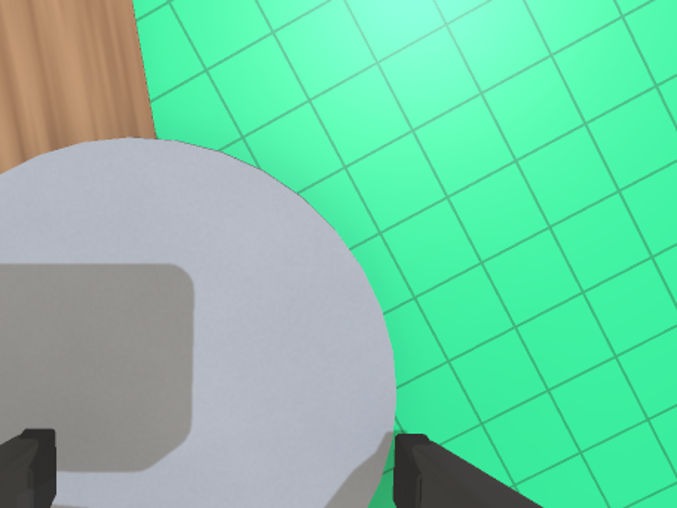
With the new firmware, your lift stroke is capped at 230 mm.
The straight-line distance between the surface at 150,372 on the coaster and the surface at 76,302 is 19 mm.
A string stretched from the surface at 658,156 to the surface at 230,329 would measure 83 mm.
